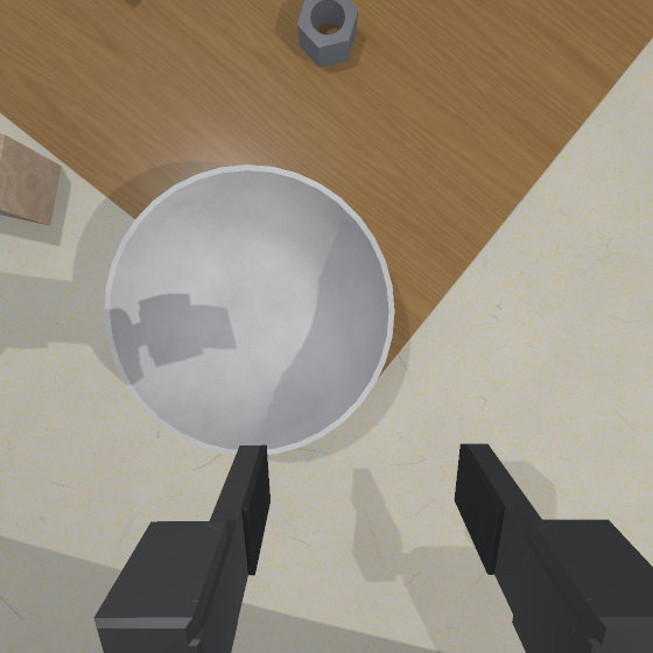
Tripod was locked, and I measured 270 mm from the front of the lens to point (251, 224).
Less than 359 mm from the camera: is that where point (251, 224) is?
Yes.

